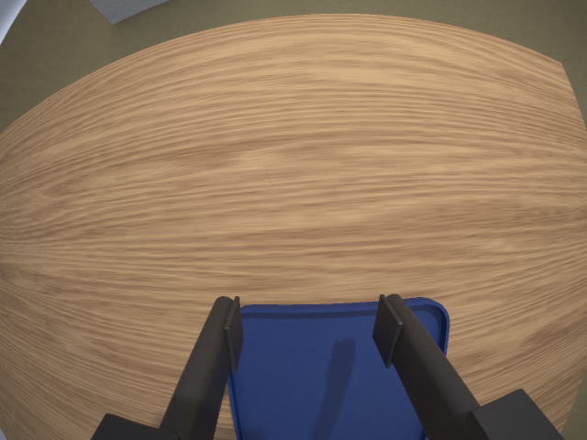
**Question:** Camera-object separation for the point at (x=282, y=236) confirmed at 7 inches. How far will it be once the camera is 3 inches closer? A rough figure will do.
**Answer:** 4 inches

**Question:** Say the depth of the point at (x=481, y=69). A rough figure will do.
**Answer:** 7 inches

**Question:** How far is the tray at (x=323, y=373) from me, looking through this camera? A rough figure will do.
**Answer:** 7 inches

